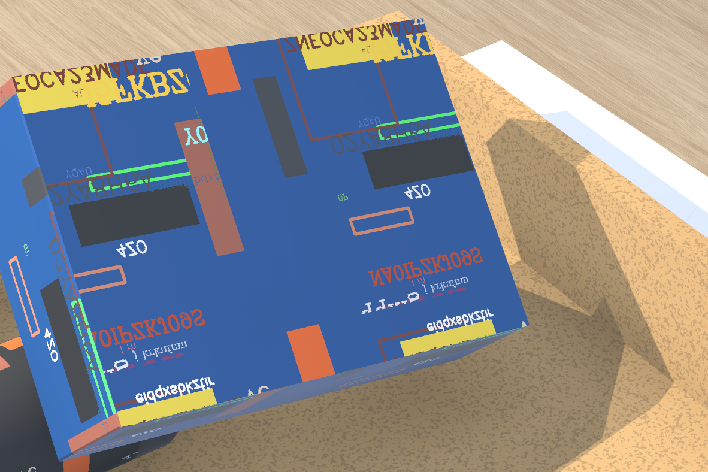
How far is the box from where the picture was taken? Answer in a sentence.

The camera sees the box at a depth of 912 mm.

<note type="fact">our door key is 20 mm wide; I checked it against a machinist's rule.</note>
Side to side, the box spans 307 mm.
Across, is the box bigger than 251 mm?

yes

